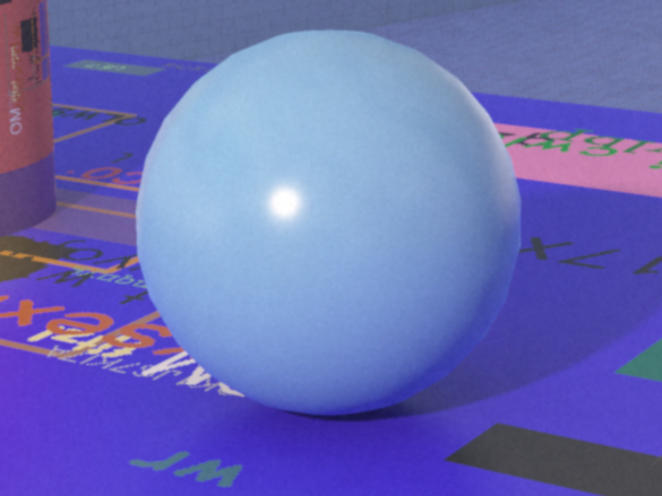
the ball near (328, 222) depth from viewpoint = 32.3 cm
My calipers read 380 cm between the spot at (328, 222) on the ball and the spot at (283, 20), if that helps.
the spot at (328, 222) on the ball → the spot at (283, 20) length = 380 cm
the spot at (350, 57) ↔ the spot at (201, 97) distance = 2.6 cm
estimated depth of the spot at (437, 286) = 33 cm
